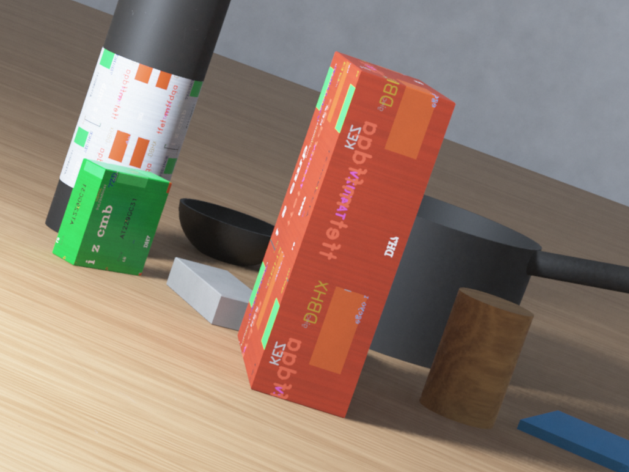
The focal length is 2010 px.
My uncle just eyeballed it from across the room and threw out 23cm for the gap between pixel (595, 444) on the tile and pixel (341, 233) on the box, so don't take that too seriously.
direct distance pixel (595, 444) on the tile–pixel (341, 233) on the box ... 32cm
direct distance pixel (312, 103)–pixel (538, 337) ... 215cm
